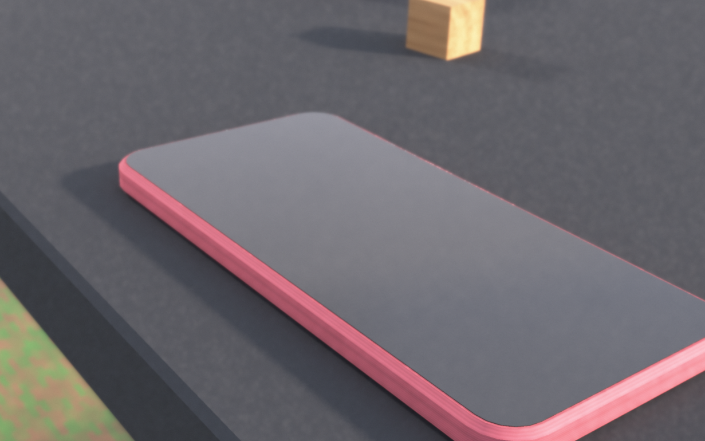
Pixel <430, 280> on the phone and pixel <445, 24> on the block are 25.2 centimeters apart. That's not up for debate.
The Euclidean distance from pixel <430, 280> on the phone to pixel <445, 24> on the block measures 25.2 centimeters.
